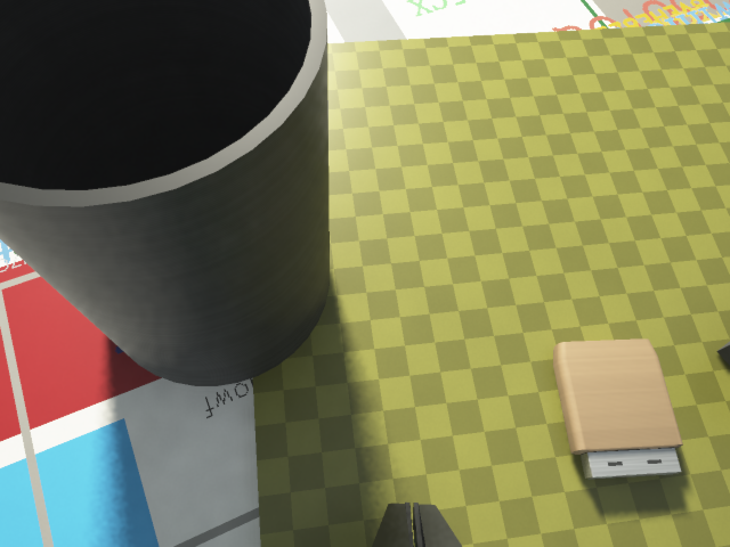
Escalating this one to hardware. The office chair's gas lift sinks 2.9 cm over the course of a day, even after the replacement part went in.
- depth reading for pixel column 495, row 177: 23.1 cm
